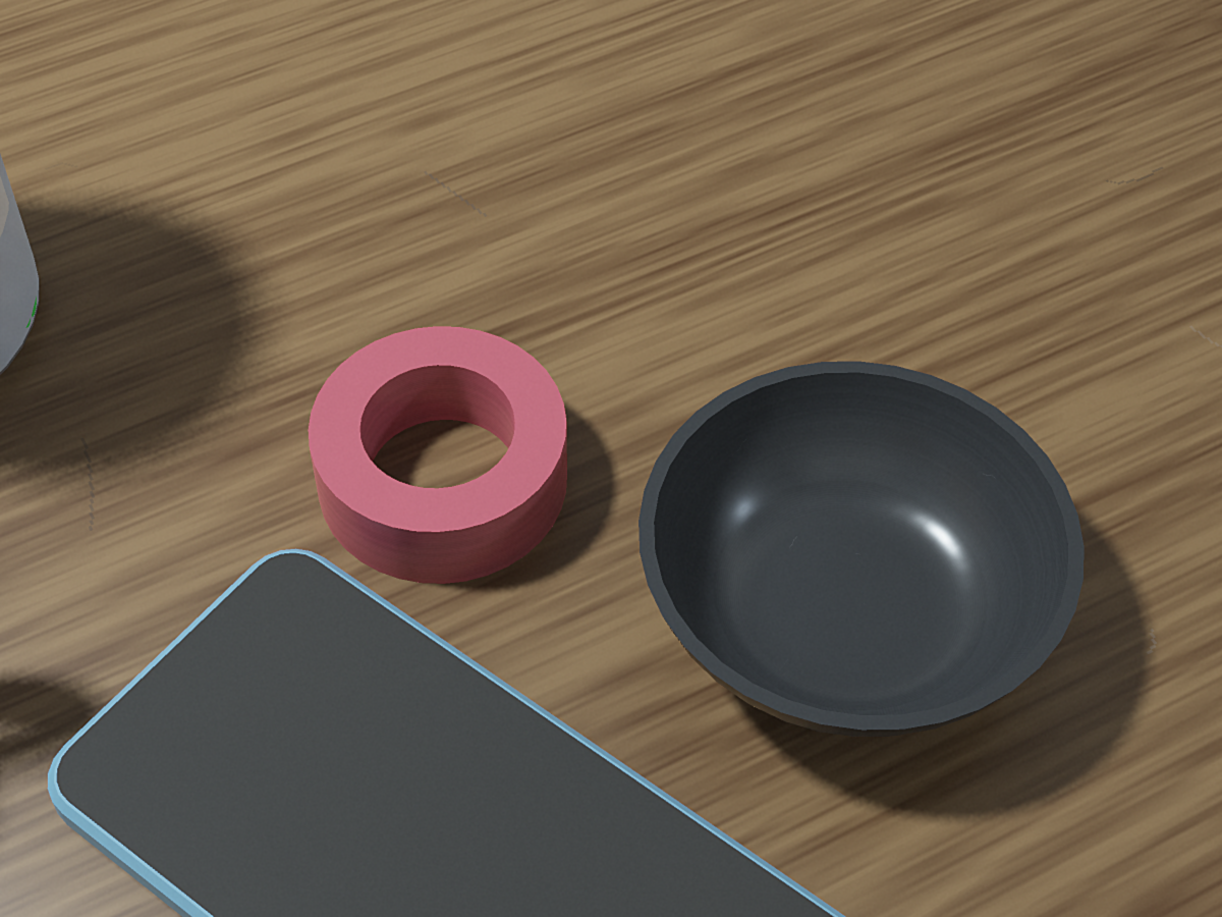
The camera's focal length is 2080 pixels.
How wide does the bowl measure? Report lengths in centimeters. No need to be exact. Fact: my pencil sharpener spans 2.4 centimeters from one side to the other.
~9 centimeters
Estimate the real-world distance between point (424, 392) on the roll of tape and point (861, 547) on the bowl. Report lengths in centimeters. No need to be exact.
~10 centimeters
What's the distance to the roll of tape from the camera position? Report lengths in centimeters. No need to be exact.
~45 centimeters
